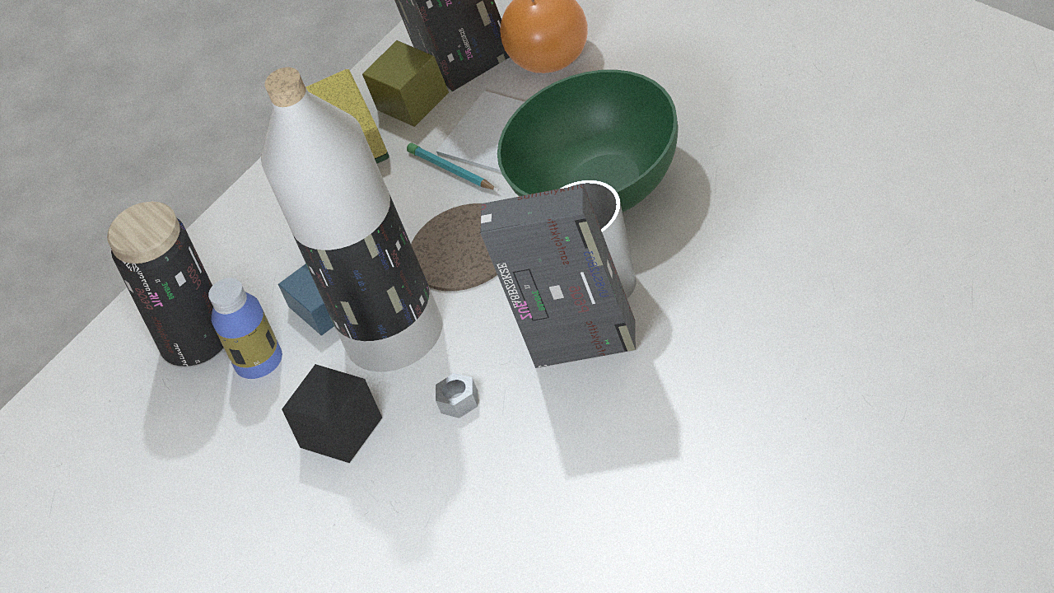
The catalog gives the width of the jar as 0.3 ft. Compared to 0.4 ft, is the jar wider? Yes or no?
No.

